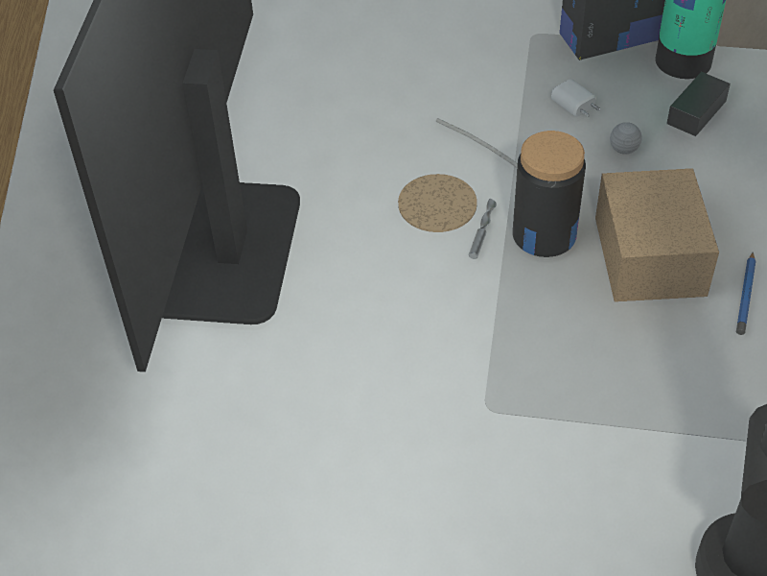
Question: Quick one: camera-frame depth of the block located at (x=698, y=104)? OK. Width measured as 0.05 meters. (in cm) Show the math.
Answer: Physical size = 5.0 cm (your figure)
Edge pixels: (684, 91), (713, 116)
Size in pixels = sqrt((713 - 684)**2 + (116 - 91)**2) = 38 px
Focal length ~ 1220 px
Depth = focal length * physical size / size in pixels = 1220 * 5.0 / 38 = 160.5 cm
